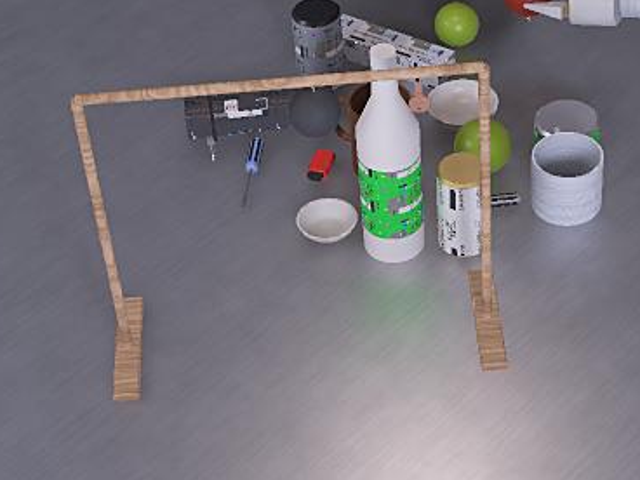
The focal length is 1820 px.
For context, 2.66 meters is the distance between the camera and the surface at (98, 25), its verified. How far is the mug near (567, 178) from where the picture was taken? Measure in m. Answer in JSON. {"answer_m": 2.23}
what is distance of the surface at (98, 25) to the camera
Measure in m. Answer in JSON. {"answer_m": 2.66}
